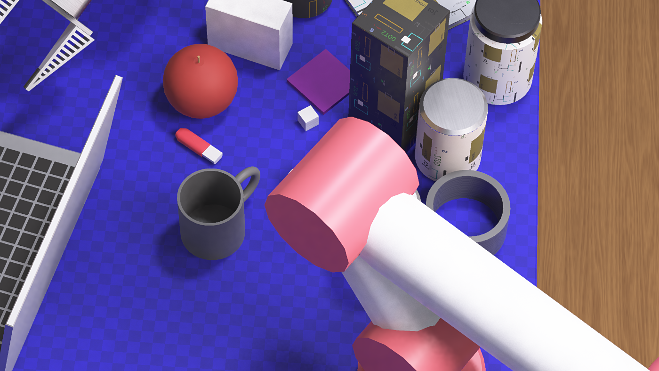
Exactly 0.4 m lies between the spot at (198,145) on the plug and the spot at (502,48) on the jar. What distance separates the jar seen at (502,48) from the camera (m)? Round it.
2.5
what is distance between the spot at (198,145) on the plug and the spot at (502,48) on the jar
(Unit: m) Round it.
0.4
